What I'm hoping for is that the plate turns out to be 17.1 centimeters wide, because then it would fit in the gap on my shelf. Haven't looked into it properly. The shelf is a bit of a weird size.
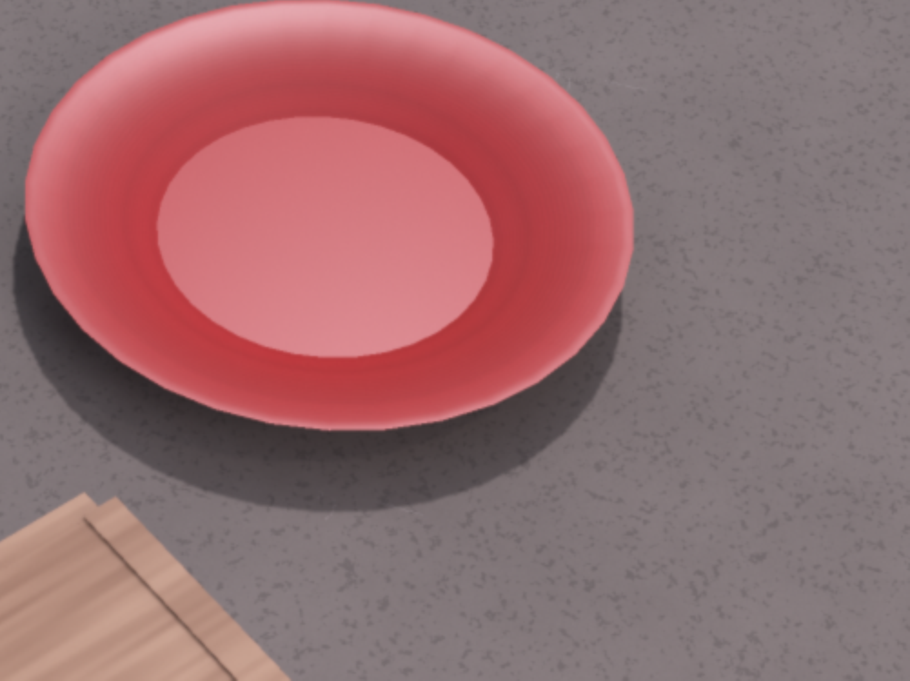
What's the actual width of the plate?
about 15.3 centimeters

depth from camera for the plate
about 64 centimeters

